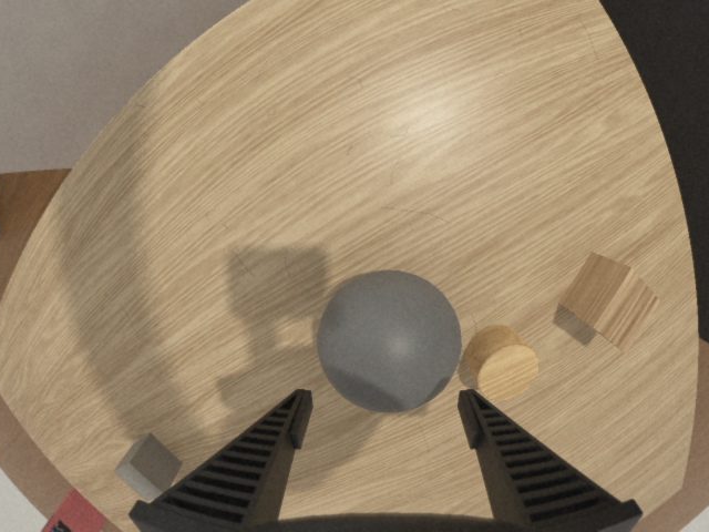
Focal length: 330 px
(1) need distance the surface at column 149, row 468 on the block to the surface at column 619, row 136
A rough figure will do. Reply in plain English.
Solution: The direct distance between the surface at column 149, row 468 on the block and the surface at column 619, row 136 works out to 0.41 metres.
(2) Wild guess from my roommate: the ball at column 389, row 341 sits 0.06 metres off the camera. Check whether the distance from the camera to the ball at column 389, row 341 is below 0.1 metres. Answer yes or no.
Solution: No.
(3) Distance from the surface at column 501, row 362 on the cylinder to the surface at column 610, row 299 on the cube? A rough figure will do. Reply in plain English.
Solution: The Euclidean distance from the surface at column 610, row 299 on the cube to the surface at column 501, row 362 on the cylinder measures 0.07 metres.
